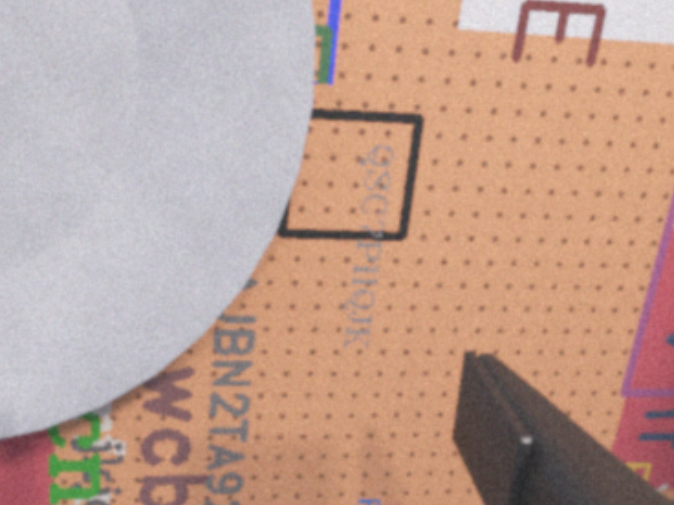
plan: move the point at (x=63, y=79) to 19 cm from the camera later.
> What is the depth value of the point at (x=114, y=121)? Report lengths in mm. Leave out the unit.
216
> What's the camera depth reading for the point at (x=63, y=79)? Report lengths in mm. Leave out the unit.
209
